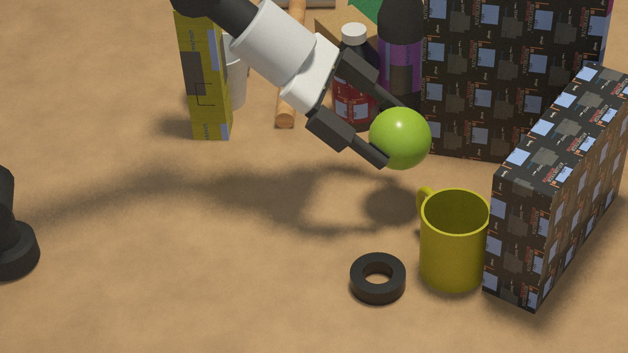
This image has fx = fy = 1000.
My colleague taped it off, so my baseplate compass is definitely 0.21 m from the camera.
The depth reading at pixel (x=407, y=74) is 1.23 m.
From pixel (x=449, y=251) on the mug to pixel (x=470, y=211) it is 0.07 m.
